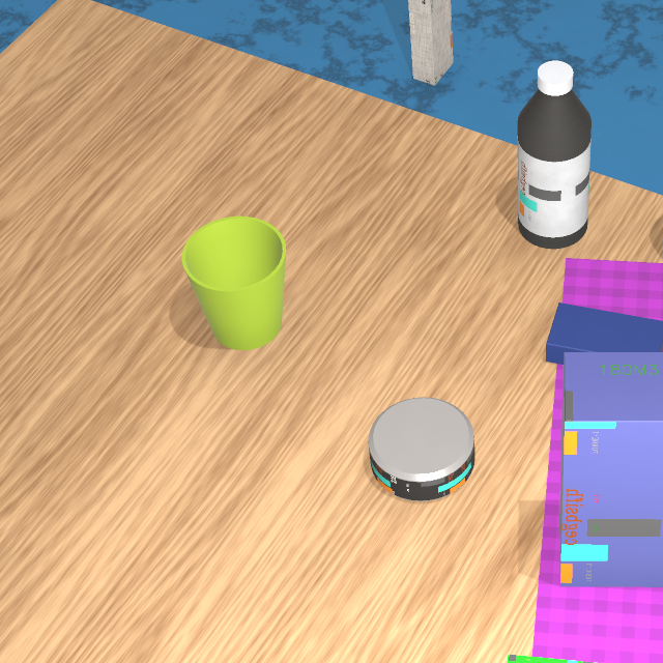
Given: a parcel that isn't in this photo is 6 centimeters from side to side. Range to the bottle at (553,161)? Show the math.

True size ~ 6.2 cm
Edge pixels: (518, 154), (589, 154)
Size in pixels = 589 - 518 = 71 px
Focal length ~ 1760 px
Distance = focal length * true size / size in pixels = 1760 * 6.2 / 71 = 153.7 cm
